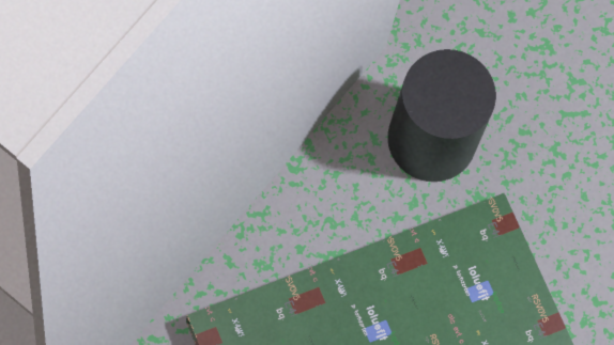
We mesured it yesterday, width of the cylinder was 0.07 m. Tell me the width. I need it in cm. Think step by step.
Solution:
True span ≈ 7.0 cm (given)
There's nothing to calculate: the width is 7.0 cm.
